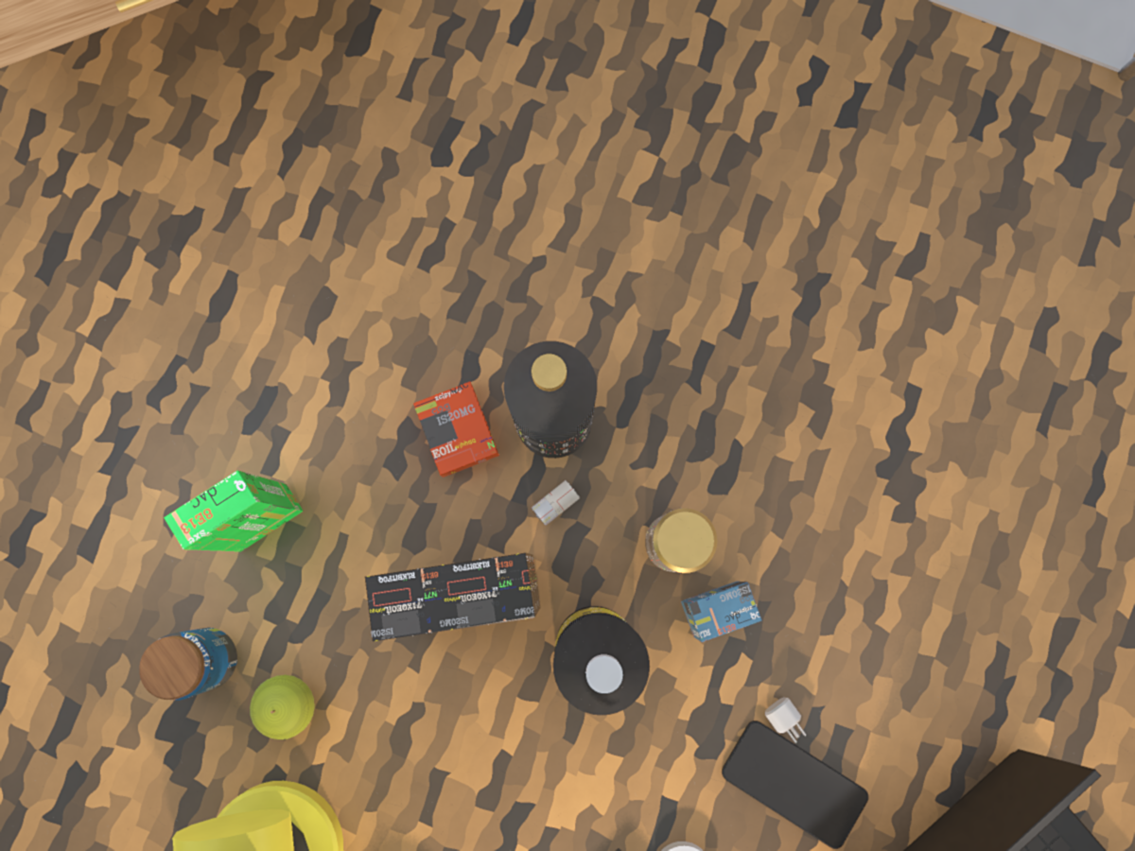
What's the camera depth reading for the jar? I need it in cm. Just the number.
104.9
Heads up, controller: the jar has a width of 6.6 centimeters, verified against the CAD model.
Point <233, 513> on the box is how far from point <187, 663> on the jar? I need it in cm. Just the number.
17.2
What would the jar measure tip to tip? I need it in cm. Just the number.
11.1
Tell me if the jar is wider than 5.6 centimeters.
yes
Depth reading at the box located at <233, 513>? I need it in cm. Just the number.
100.5
